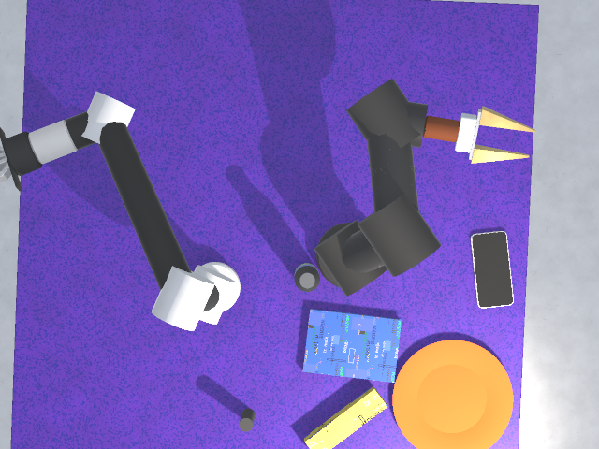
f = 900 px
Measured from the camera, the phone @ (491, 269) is 1.91 m away.
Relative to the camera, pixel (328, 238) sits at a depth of 1.88 m.
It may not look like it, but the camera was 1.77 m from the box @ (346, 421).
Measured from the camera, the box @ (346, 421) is 1.77 m away.
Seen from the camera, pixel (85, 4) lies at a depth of 1.79 m.
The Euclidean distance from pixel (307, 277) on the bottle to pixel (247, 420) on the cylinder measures 0.31 m.
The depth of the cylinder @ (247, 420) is 1.72 m.
